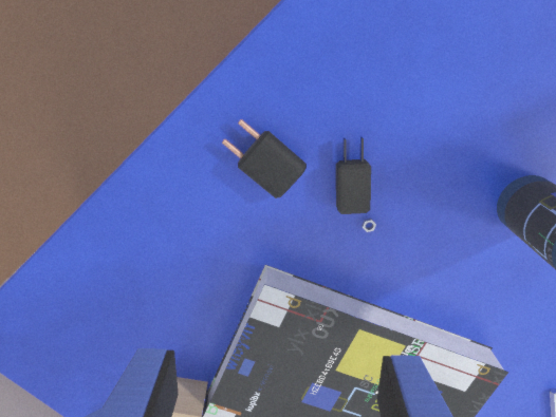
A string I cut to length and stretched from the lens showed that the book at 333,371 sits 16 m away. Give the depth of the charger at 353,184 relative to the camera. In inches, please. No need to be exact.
14 inches
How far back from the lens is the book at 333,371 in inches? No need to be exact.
16 m can't be right. It looks like about 16 inches.
